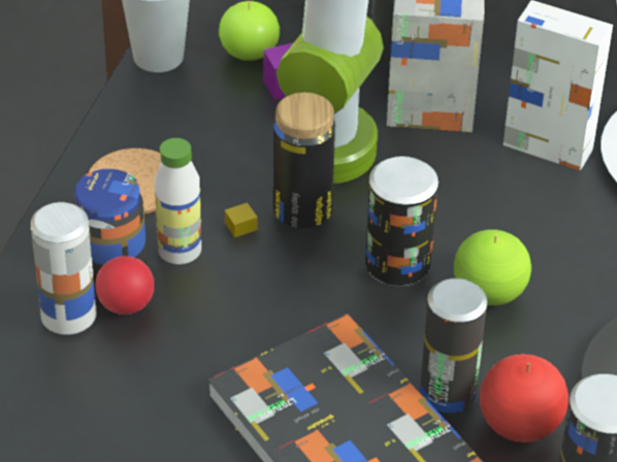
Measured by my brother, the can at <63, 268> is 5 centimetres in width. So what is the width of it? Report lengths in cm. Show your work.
Real size ≈ 5.0 cm (as stated)
There's nothing to calculate: the width is 5.0 cm.
